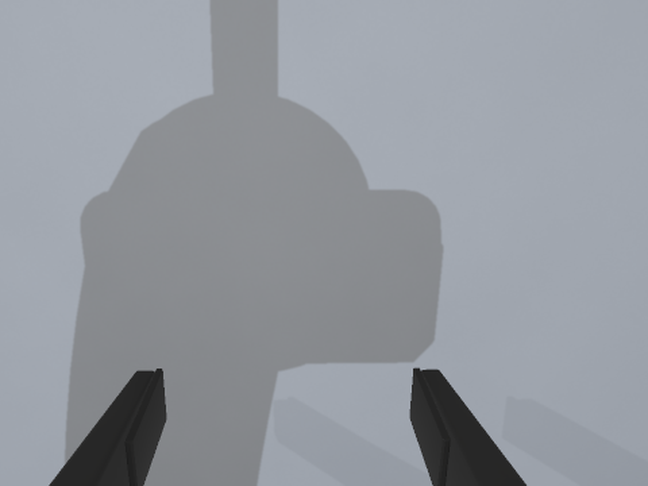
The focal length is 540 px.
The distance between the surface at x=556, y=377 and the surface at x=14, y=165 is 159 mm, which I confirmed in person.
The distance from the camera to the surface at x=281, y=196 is 138 mm.
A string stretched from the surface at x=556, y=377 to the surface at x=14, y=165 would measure 159 mm.
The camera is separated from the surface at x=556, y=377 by 162 mm.
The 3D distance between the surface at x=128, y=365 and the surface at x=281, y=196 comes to 65 mm.
